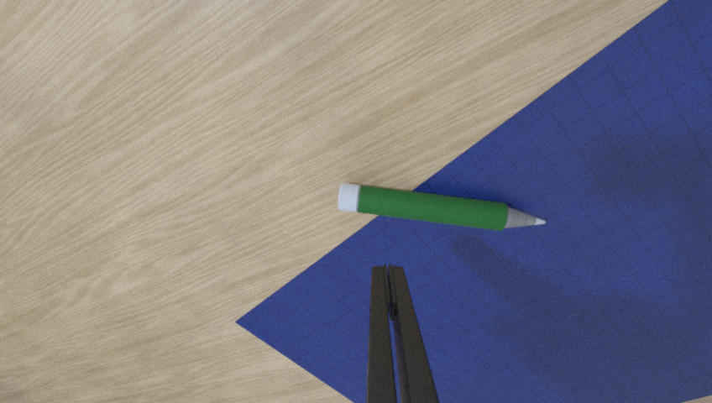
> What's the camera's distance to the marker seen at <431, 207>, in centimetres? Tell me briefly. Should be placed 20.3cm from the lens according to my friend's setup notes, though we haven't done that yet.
Estimated at 15.8cm.
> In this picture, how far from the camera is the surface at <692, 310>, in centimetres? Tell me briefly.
Depth: 18.7cm.
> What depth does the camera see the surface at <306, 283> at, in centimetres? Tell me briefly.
Approximately 21.5cm.
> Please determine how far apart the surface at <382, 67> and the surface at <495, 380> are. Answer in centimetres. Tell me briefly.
About 24.6cm, straight-line.
